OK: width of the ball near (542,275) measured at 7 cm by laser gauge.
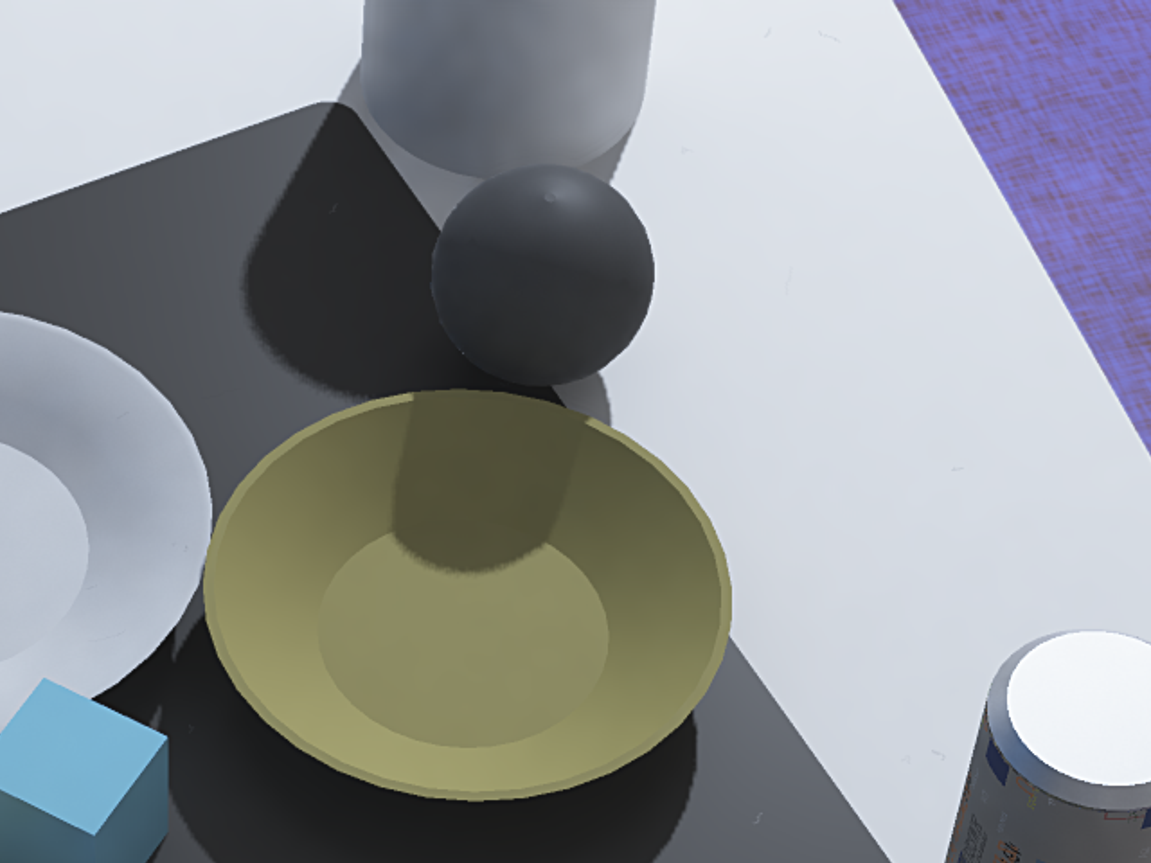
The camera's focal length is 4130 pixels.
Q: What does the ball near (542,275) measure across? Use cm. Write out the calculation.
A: Physical span = 7.0 cm (from the question)
There's nothing to calculate: the width is 7.0 cm.
